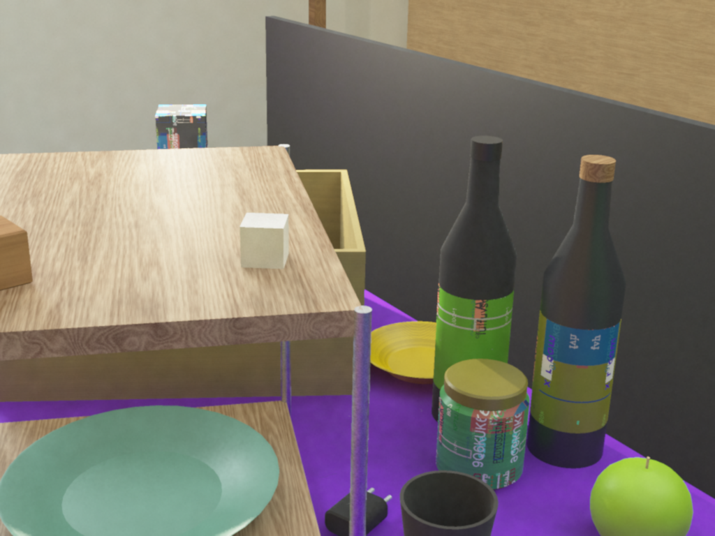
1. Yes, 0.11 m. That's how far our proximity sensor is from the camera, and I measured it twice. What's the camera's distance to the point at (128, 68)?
4.308 m.
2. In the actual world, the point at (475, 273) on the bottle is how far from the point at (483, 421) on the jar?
0.147 m.
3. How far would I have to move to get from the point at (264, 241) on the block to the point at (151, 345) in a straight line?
0.108 m.
